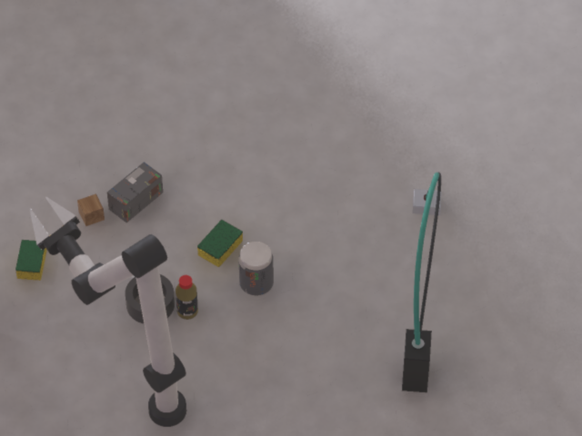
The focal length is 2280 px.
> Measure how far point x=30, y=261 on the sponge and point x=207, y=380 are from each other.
Looks like 1.7 feet.
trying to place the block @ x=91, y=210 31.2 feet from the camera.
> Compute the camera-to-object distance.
It's roughly 17.2 feet from the lens.
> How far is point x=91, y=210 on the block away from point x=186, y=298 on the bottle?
The distance is about 1.2 feet.
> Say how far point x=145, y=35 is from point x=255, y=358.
Roughly 3.3 feet in a straight line.
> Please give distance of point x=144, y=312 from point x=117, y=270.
The distance is about 0.4 feet.
